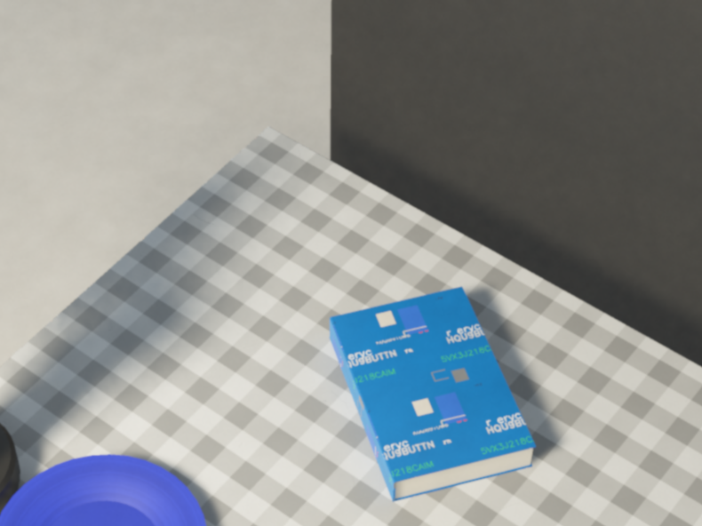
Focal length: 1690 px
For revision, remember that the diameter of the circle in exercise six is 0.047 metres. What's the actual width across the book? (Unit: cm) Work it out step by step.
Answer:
Depth ~ 149.3 cm
Endpoints: (361, 418), (498, 366)
Span in pixels = sqrt((498 - 361)**2 + (418 - 366)**2) = 147 px
Real span = depth * span in pixels / focal length = 149.3 * 147 / 1690 = 13.0 cm
